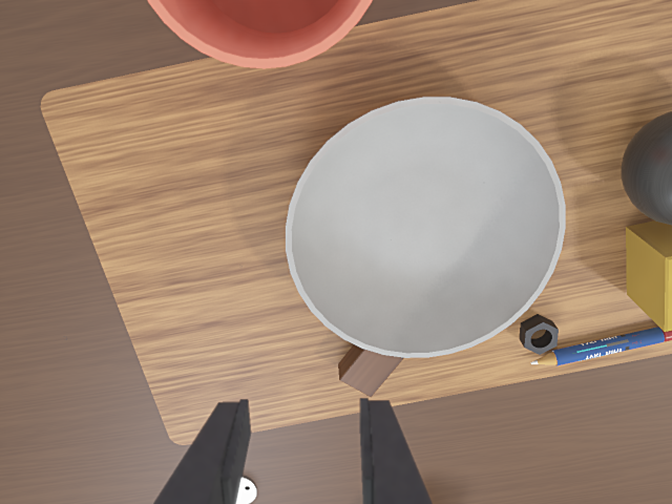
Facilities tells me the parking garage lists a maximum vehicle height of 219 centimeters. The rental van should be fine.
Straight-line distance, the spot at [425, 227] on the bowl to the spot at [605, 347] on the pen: 13 centimeters.
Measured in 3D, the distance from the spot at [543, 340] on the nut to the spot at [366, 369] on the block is 11 centimeters.
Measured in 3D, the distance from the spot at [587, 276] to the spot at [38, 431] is 34 centimeters.
